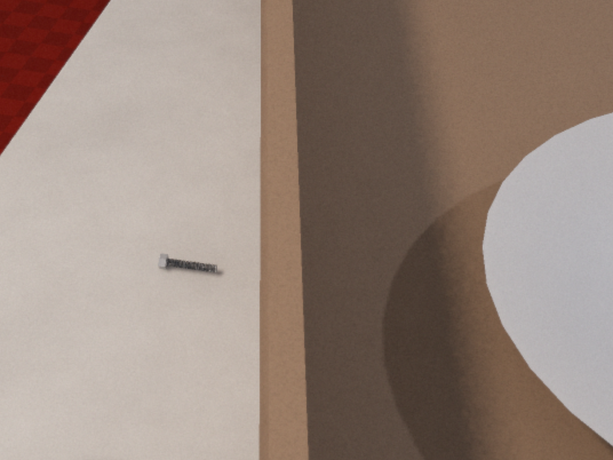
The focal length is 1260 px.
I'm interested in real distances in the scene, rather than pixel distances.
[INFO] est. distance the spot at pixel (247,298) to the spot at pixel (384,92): 137mm.
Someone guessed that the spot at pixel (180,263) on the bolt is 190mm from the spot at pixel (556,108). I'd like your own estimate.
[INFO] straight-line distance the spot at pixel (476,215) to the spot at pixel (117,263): 130mm.
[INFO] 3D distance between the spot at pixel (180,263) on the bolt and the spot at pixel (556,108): 179mm.
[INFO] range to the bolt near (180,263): 428mm.
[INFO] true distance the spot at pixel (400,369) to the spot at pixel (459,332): 27mm.
